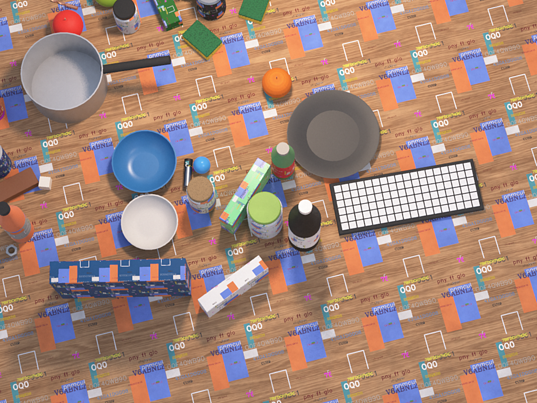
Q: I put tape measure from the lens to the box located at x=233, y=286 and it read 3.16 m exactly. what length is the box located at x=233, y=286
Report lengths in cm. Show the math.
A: Depth ≈ 316.0 cm (as stated)
Opposite edges: (202, 309), (265, 263)
Size in pixels = √((265 − 202)² + (309 − 263)²) = 78 px
Focal length ≈ 1350 px
Actual size = depth × size in pixels / focal length = 316.0 × 78 / 1350 = 18.3 cm
